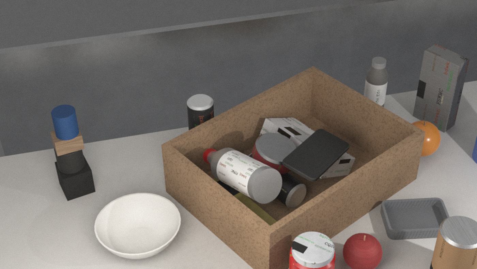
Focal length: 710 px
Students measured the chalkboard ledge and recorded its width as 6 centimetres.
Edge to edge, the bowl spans 15 centimetres.
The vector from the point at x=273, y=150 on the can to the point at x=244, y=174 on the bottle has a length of 12 centimetres.
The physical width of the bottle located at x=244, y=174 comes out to 6 centimetres.
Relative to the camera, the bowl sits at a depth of 133 centimetres.
